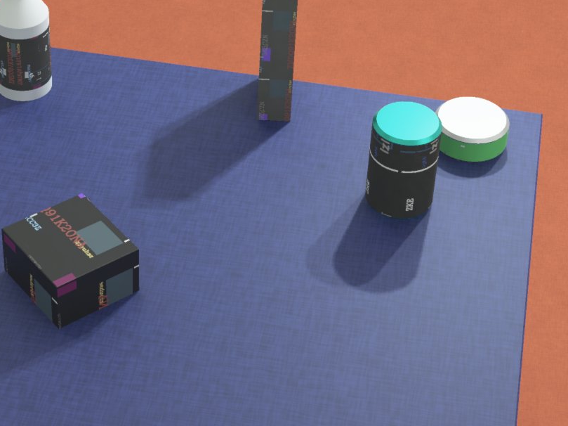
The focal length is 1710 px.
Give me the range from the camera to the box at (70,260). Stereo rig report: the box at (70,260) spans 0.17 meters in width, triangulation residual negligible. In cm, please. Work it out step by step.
True size ≈ 17.0 cm (given)
Opposite edges: (18, 284), (123, 234)
Apparent size = sqrt((123 - 18)^2 + (284 - 234)^2) = 116 px
Distance from the camera = focal length * true size / apparent size = 1710 * 17.0 / 116 = 250.6 cm
